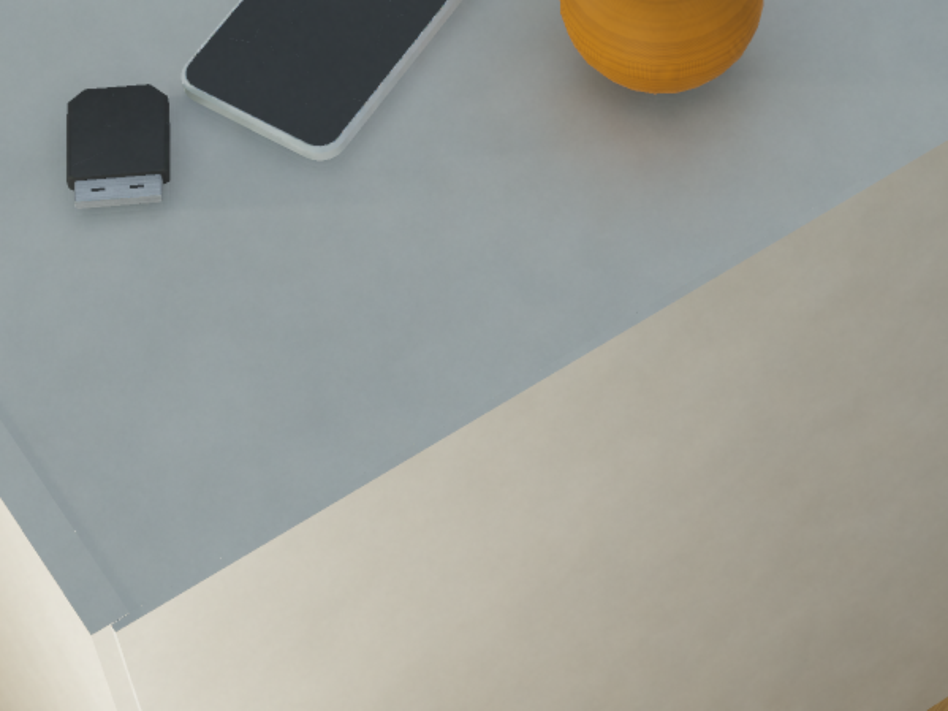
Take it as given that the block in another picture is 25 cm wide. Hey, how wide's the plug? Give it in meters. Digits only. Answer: 0.038
